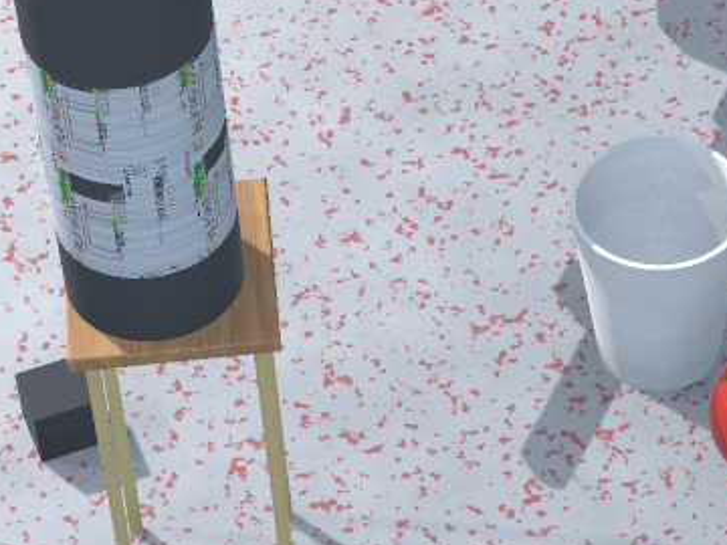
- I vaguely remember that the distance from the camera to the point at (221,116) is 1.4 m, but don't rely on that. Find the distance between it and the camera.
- 1.54 m.
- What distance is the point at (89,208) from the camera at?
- 1.54 m.
